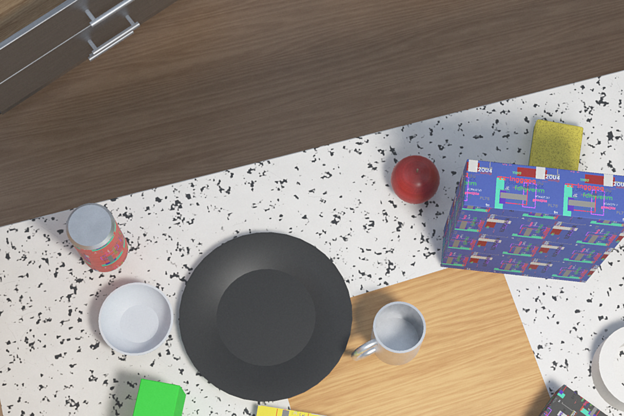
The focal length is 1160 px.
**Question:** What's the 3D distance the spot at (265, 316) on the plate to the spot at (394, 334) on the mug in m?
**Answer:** 0.18 m

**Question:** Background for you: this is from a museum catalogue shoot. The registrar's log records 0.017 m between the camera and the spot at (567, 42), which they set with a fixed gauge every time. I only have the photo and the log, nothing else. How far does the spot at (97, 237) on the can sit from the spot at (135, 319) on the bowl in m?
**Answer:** 0.15 m

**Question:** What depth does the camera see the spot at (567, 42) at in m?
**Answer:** It looks closer to 2.66 m, so I'd double-check that 0.017 m.

